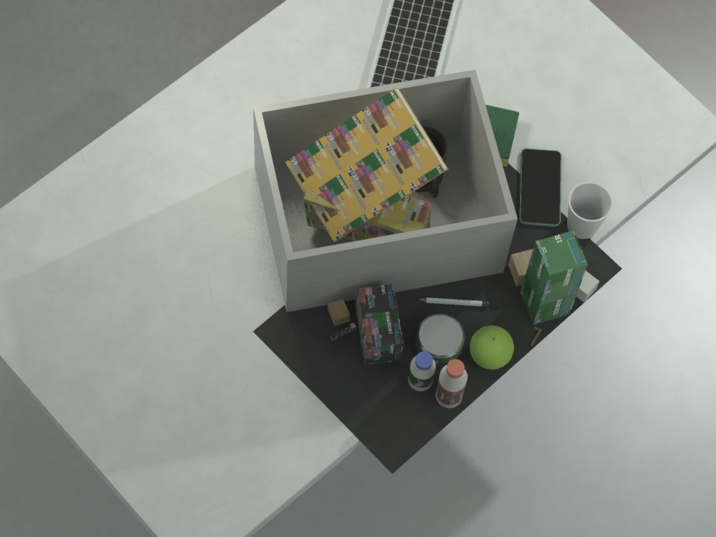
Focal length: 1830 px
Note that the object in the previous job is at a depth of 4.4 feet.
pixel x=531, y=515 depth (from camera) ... 12.7 feet
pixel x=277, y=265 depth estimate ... 10.8 feet
